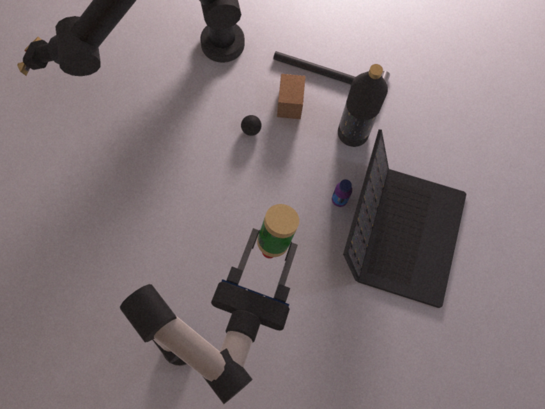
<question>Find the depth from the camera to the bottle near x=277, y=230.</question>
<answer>About 40.1 inches.</answer>
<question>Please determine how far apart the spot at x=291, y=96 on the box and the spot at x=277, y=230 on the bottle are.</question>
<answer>About 23.2 inches.</answer>
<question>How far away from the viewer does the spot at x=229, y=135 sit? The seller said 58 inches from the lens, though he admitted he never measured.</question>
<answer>About 60.9 inches.</answer>
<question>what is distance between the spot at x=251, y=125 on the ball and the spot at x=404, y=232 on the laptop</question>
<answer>About 19.3 inches.</answer>
